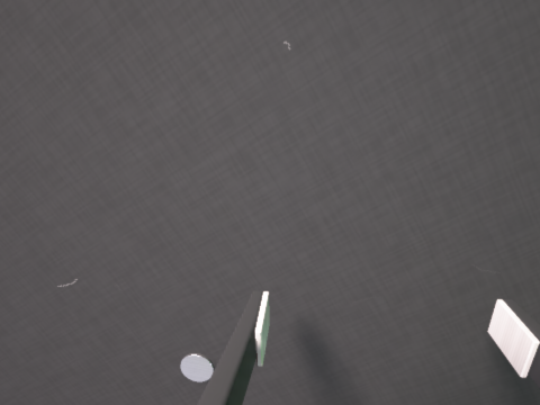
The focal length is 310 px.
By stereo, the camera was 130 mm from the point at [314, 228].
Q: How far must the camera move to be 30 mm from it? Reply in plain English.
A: That comes to 100 mm.
